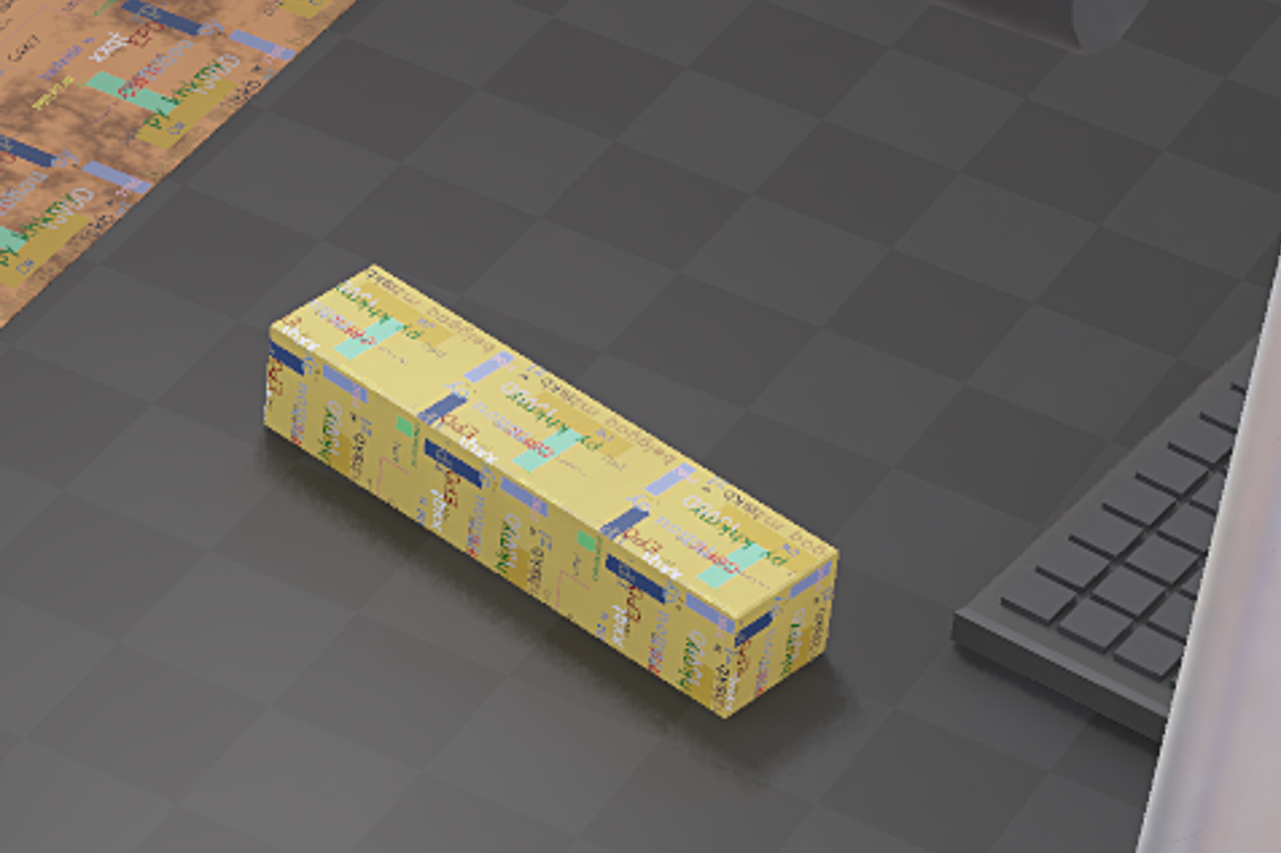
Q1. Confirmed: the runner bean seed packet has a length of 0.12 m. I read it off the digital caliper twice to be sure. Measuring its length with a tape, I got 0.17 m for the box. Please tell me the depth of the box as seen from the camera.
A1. 1.64 m

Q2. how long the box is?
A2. 0.17 m

